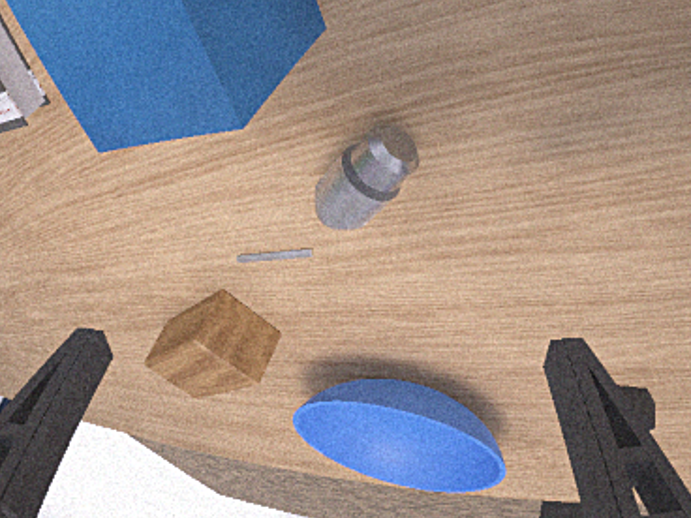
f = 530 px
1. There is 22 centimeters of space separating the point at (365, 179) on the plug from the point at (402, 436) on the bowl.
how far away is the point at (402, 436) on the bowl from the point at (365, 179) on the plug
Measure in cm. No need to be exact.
22
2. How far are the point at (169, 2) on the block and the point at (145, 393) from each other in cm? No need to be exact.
44
